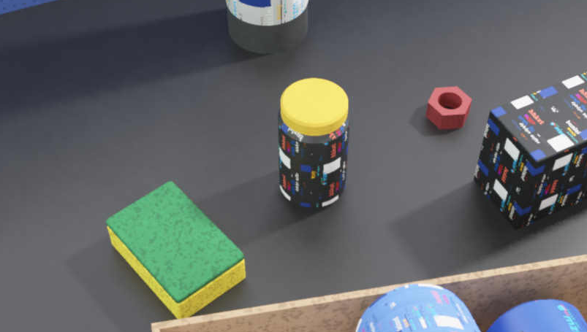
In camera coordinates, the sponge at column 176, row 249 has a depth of 75.1 cm.
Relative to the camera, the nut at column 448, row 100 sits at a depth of 90.1 cm.
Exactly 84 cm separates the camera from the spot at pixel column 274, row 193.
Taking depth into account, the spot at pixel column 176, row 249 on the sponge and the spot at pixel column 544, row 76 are 44.4 cm apart.
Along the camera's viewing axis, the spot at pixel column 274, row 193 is 84 cm out.
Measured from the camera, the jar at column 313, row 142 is 75.4 cm away.
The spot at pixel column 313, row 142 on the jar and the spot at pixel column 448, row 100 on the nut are 21.4 cm apart.
